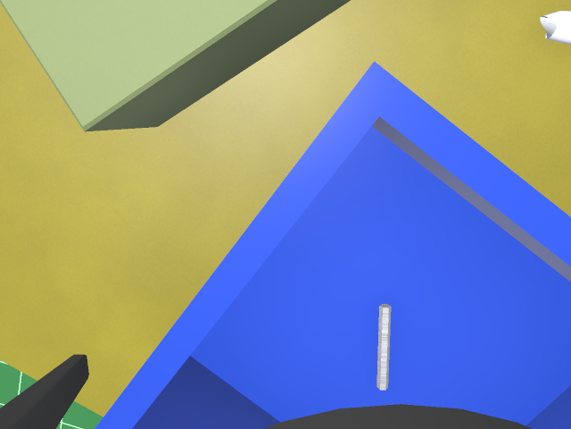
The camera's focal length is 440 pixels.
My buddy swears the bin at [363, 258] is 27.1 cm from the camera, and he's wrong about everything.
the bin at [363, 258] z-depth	15.8 cm.
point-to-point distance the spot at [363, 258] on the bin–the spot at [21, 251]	13.4 cm.
